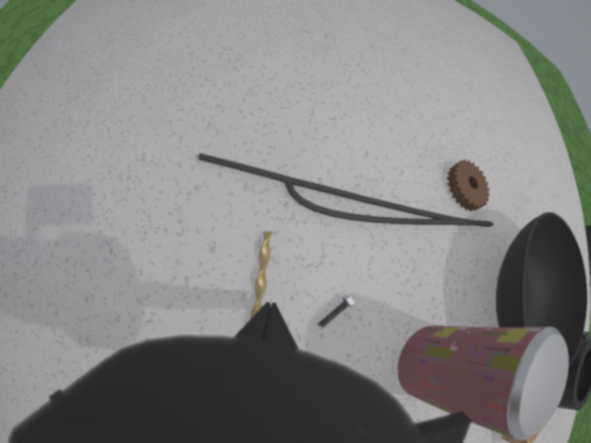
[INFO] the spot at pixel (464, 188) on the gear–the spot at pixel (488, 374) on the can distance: 0.19 meters
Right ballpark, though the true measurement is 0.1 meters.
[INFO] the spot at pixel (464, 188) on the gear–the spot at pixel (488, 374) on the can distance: 0.1 meters
